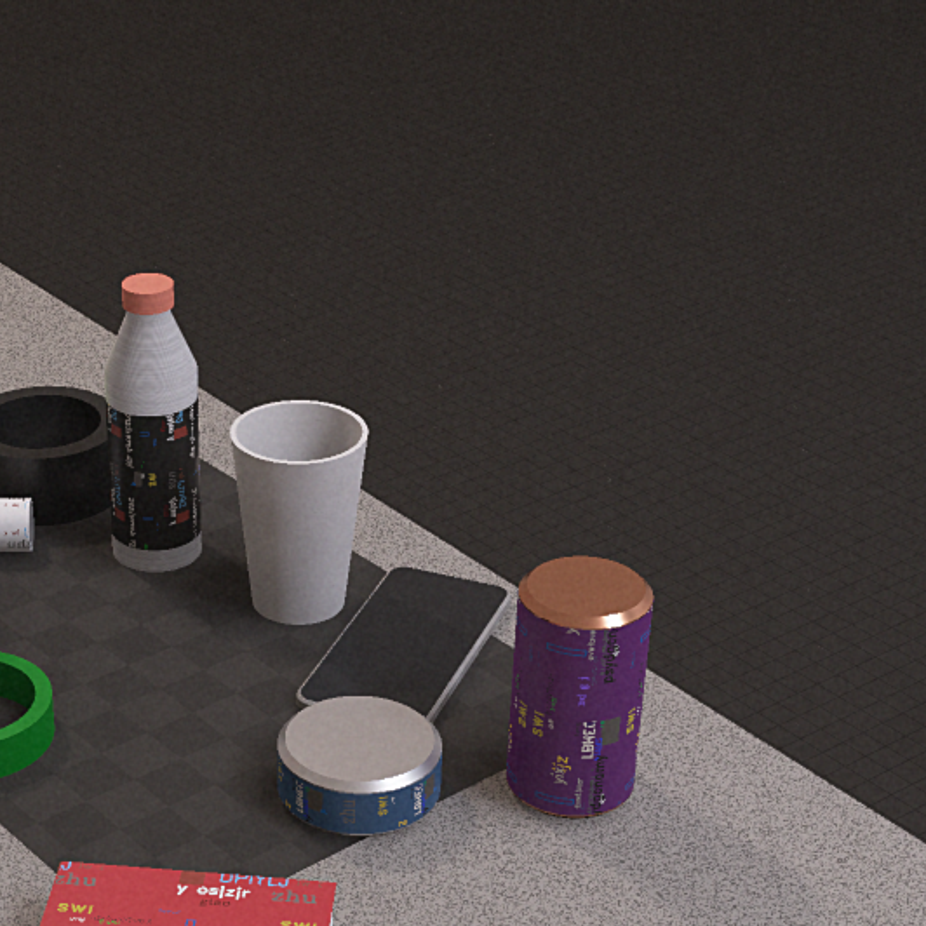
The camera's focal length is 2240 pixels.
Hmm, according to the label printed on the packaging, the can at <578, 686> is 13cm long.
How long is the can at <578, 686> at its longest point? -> 13cm
